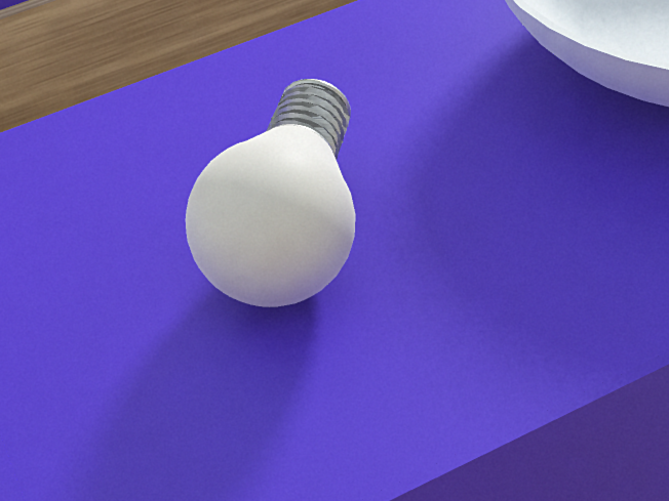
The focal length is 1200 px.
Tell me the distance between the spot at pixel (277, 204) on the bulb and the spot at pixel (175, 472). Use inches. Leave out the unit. 3.3
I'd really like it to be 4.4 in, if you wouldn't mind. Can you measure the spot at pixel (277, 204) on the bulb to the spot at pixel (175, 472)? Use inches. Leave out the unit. 3.3
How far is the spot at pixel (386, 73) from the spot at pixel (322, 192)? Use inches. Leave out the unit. 4.9
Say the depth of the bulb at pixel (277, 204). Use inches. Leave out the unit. 13.9
